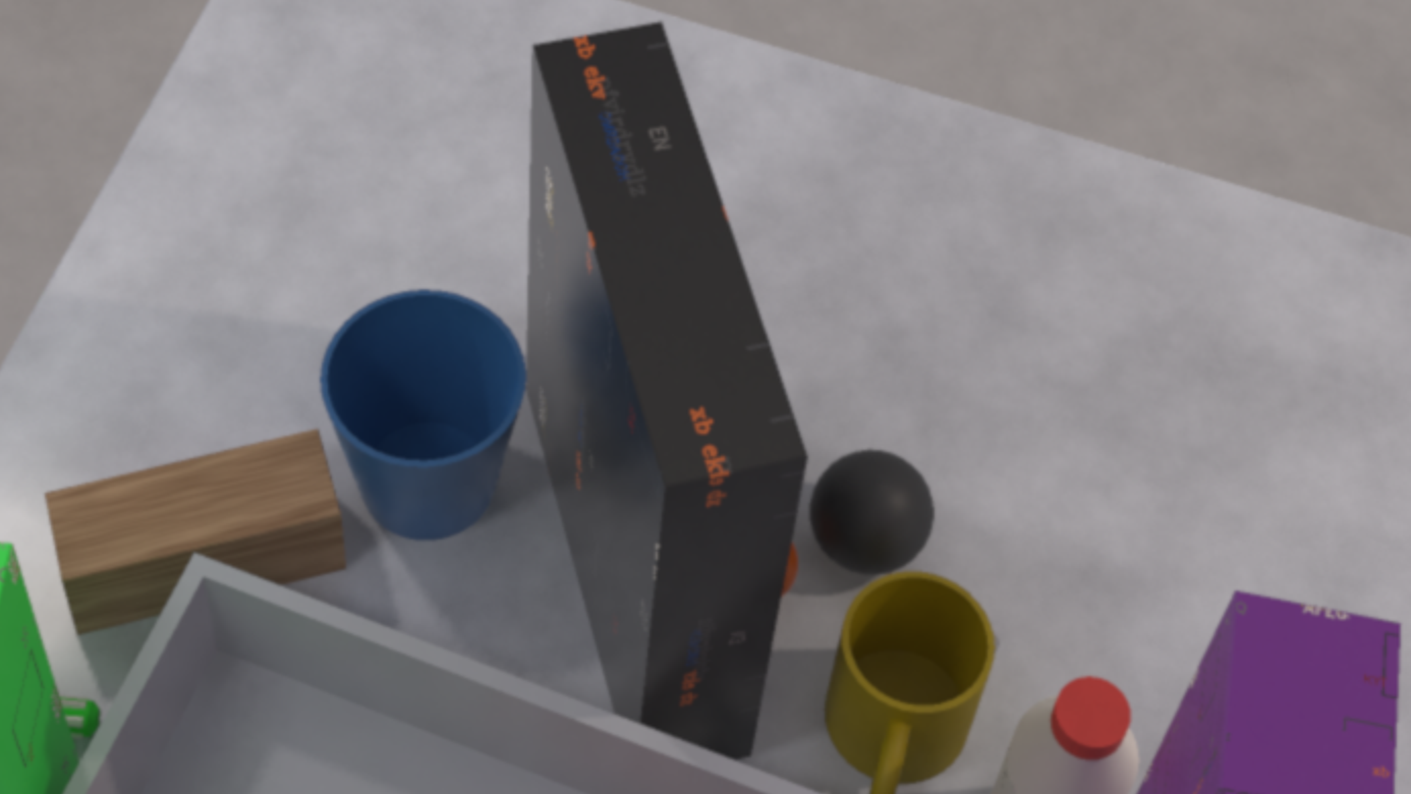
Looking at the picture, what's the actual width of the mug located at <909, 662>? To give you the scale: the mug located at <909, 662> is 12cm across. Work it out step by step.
Actual size ≈ 12.0 cm (your figure)
No estimate is needed, so the answer is 12.0 cm.
